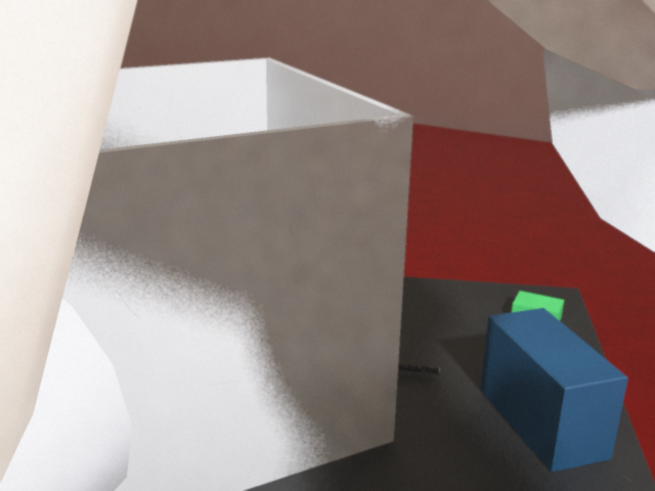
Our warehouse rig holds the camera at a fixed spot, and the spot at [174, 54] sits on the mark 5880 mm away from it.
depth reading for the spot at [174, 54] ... 5880 mm
